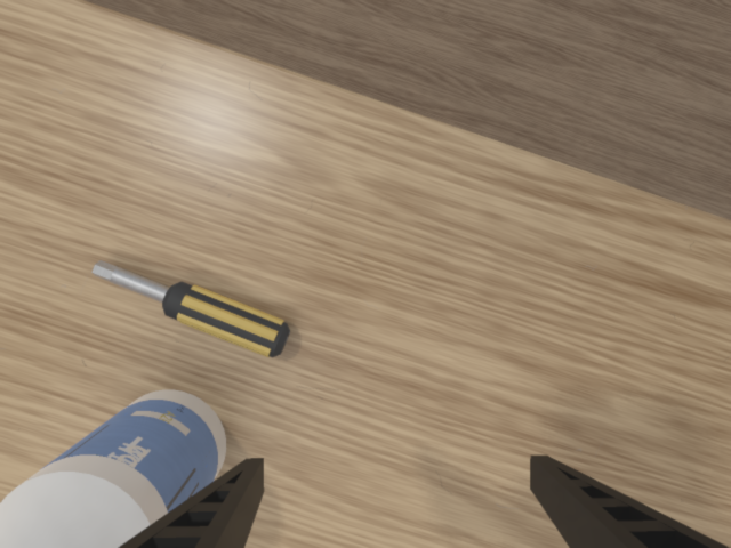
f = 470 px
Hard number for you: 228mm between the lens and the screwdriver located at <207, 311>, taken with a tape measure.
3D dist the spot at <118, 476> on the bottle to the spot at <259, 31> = 965mm
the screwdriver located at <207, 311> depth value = 228mm
